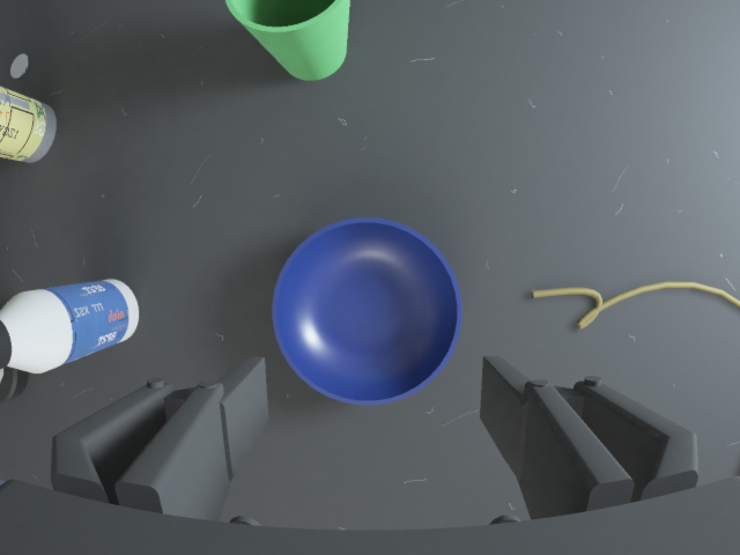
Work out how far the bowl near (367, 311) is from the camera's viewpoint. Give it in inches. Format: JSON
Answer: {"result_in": 12.3}
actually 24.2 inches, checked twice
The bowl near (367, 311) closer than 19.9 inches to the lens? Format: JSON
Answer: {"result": false}
